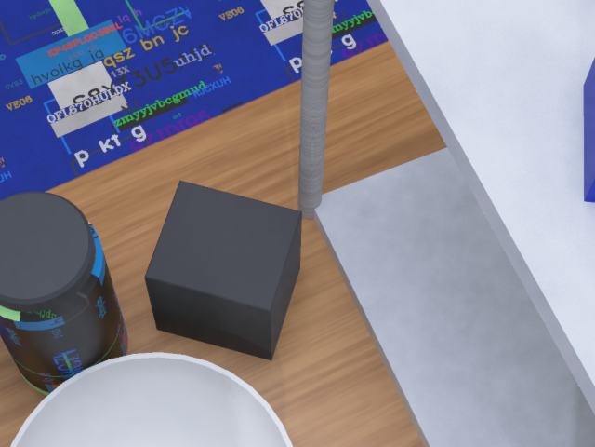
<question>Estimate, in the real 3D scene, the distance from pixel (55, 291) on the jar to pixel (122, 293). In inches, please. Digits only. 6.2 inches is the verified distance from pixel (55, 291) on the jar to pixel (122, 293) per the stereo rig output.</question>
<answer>6.2</answer>
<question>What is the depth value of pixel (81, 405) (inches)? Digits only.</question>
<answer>28</answer>
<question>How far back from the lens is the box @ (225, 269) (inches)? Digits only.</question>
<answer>27.3</answer>
